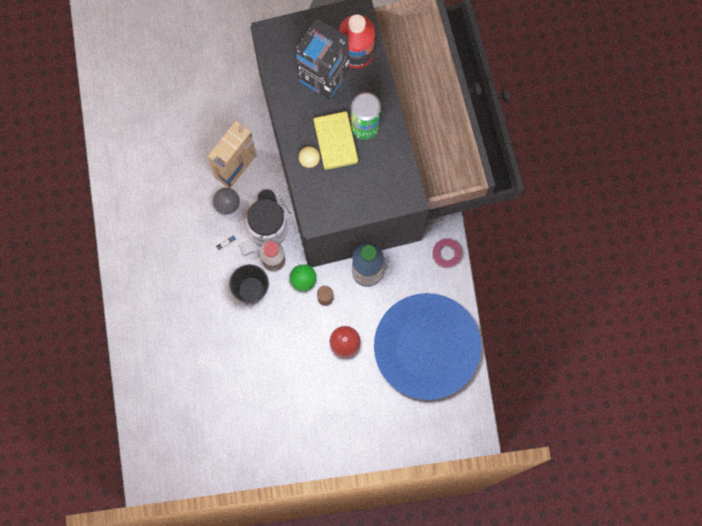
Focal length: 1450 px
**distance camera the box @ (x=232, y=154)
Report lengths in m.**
about 2.87 m

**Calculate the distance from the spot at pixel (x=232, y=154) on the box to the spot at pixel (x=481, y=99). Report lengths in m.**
about 0.52 m

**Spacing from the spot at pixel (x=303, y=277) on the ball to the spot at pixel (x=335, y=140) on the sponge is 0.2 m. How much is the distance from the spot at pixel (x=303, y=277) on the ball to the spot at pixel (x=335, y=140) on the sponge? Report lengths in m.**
0.2 m

